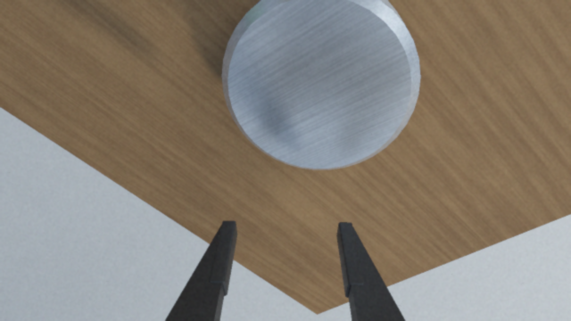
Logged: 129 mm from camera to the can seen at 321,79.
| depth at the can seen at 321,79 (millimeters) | 129 |
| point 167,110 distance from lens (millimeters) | 192 |
